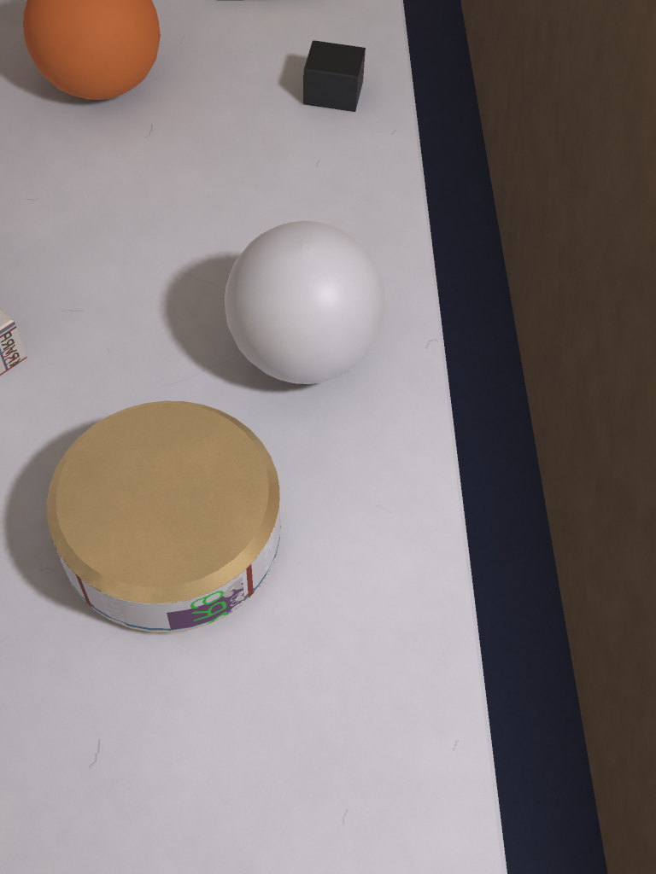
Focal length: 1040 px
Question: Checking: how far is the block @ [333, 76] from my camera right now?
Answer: about 527 millimeters

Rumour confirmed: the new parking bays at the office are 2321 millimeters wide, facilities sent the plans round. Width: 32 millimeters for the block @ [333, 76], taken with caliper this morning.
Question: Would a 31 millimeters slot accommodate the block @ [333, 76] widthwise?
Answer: no

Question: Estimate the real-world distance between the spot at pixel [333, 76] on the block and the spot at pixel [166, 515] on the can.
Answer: about 283 millimeters

